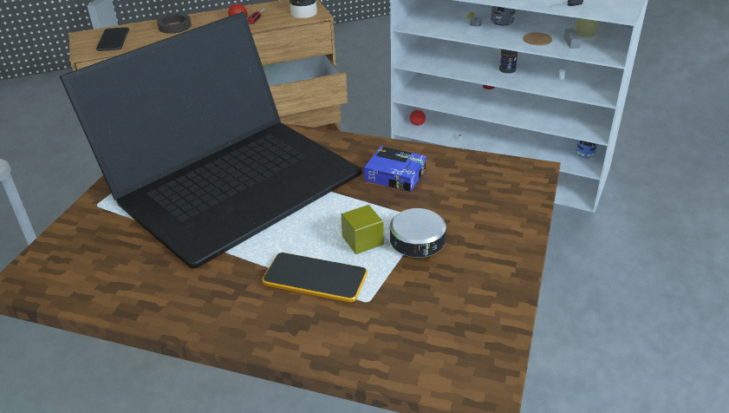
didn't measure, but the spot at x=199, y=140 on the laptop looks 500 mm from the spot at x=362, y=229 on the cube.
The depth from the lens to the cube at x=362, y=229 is 1031 mm.
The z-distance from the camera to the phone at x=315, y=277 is 1006 mm.
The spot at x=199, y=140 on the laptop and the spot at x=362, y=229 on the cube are 396 mm apart.
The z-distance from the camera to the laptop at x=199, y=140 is 1248 mm.
